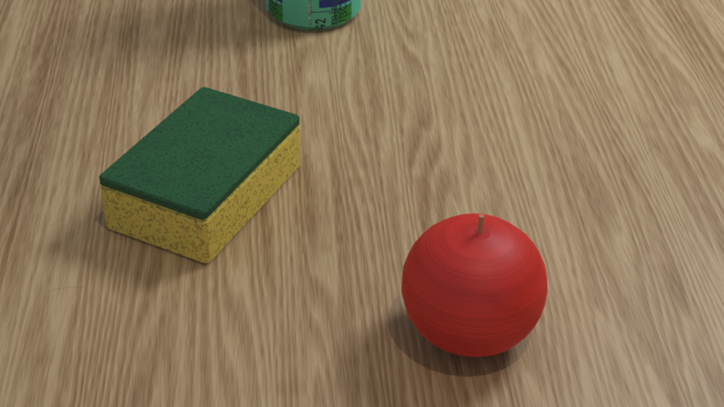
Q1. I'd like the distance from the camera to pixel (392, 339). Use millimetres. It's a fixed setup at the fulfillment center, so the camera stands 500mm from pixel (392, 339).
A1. 500mm

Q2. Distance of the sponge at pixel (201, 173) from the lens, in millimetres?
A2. 538mm

